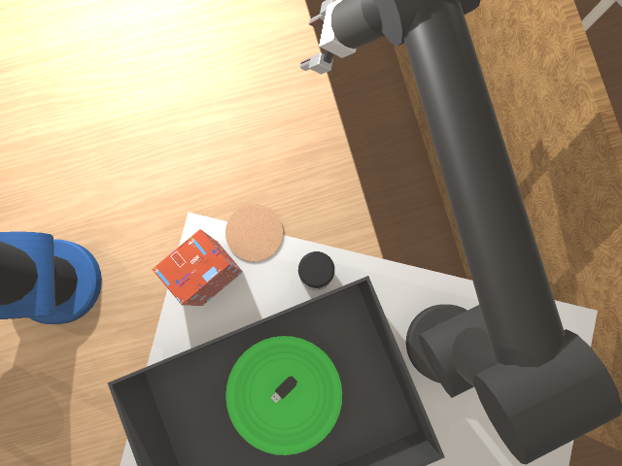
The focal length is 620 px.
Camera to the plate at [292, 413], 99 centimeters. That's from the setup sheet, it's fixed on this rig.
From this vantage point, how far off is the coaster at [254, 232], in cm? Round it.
103 centimeters
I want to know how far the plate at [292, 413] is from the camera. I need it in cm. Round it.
99 centimeters
